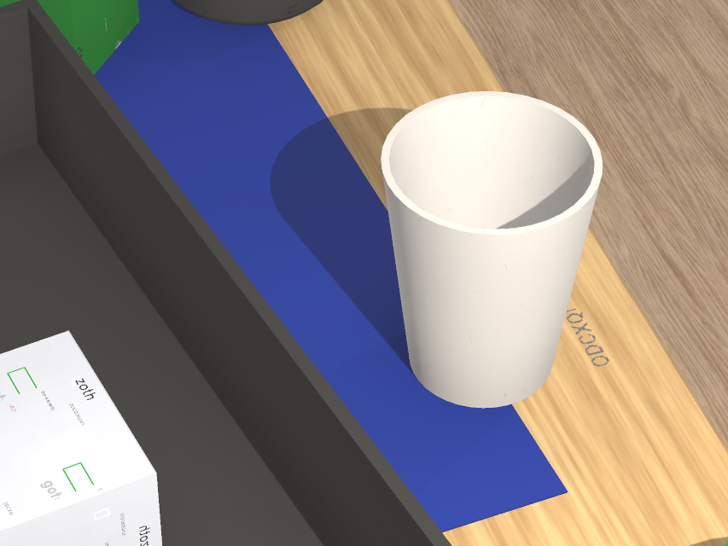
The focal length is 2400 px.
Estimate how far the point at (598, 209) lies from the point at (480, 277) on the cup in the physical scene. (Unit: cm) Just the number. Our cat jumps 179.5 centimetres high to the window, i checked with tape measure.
126.6
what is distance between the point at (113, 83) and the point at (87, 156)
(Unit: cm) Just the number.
9.6
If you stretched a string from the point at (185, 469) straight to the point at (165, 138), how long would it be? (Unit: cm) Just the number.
19.7
